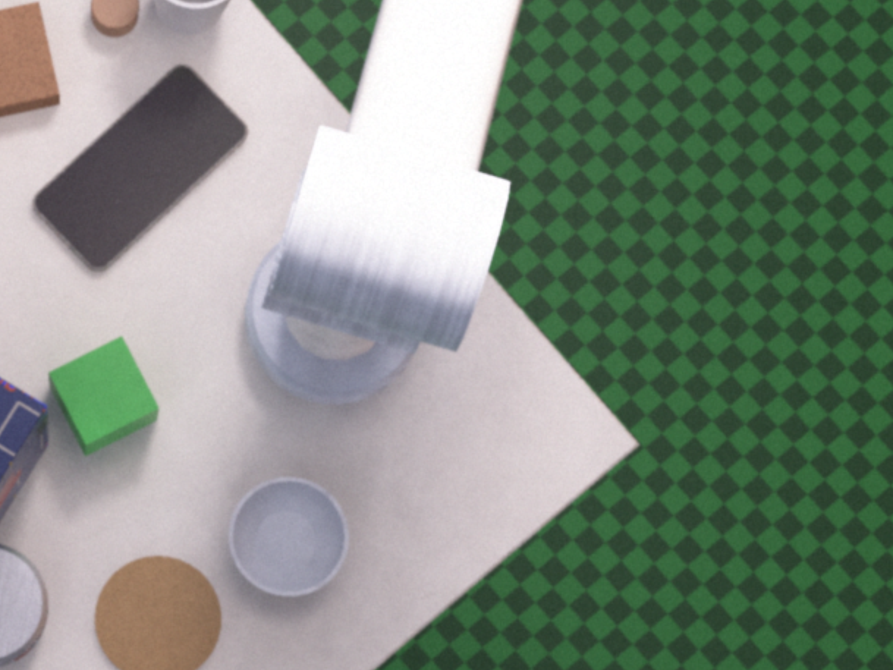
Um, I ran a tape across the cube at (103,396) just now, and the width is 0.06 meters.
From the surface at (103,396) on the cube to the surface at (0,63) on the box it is 0.26 meters.
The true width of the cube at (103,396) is 0.06 meters.
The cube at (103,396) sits 2.19 meters from the camera.
